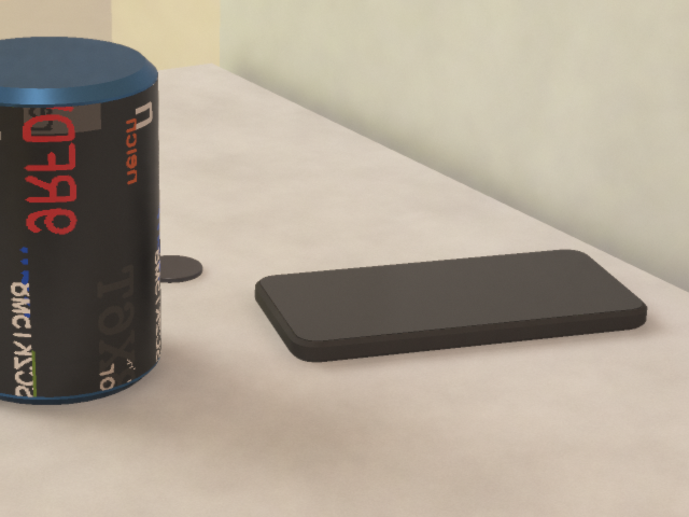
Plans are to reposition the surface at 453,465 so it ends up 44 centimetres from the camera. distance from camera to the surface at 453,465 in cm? About 54.8 cm.
